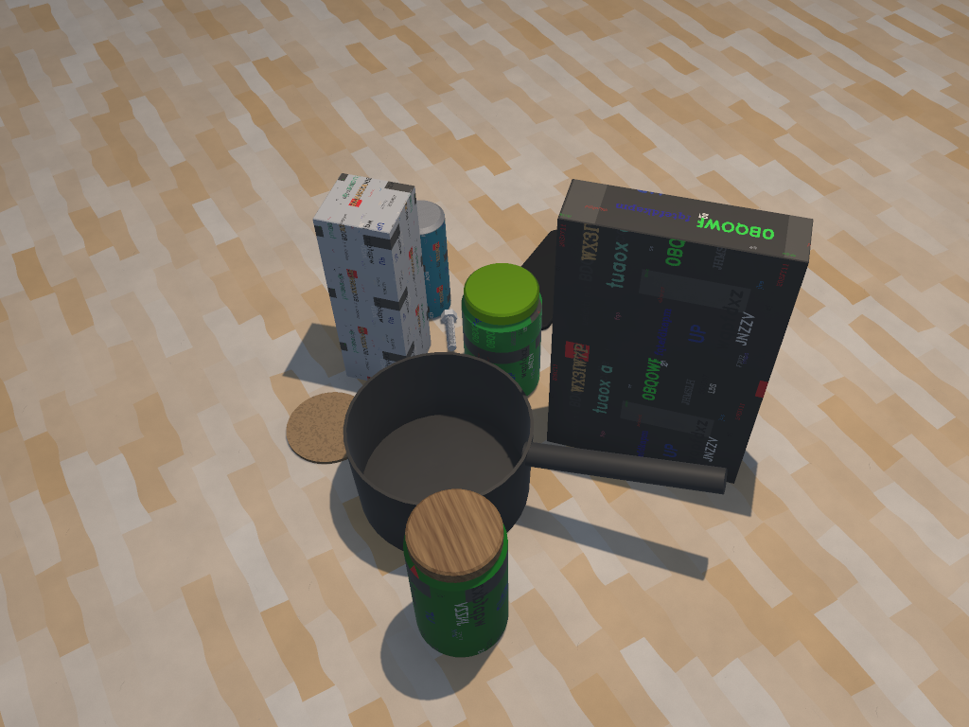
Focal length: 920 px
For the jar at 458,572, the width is 76 millimetres.
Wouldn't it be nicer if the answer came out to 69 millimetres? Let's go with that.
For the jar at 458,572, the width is 76 millimetres.
